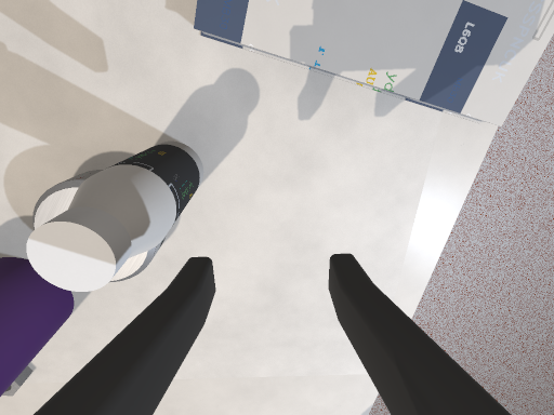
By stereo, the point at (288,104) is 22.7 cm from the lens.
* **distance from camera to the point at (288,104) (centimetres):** 22.7
